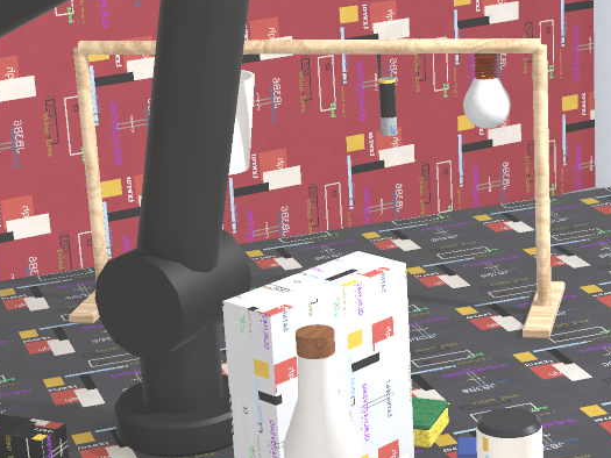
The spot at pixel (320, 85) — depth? 5.15 m
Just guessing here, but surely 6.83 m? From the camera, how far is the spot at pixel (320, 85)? 5.15 m
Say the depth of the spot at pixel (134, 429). 1.71 m
